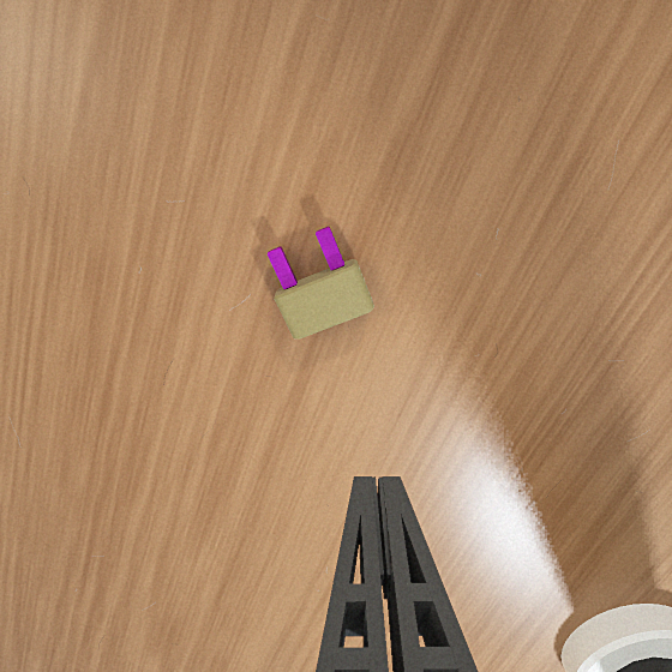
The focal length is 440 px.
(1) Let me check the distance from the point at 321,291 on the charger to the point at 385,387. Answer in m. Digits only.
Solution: 0.064
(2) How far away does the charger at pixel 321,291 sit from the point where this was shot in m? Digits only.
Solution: 0.187
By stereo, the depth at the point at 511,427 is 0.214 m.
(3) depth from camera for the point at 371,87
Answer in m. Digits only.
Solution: 0.156
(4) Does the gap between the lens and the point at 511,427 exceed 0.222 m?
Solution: no
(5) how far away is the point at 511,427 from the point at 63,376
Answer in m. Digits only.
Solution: 0.21
